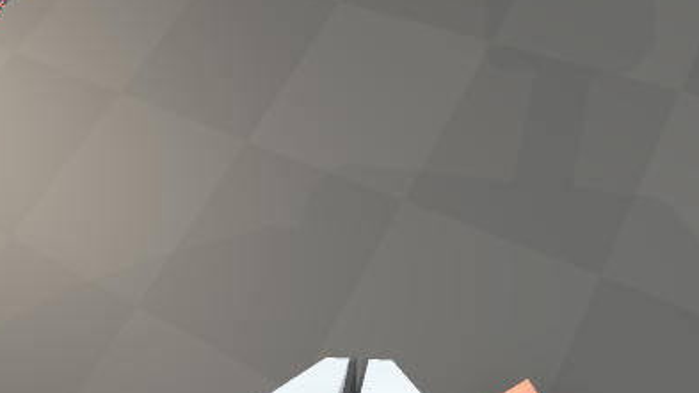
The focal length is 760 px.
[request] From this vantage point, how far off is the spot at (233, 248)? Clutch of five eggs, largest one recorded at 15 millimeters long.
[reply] 228 millimeters
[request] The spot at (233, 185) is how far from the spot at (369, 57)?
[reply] 59 millimeters
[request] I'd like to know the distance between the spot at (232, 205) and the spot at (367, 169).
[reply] 43 millimeters
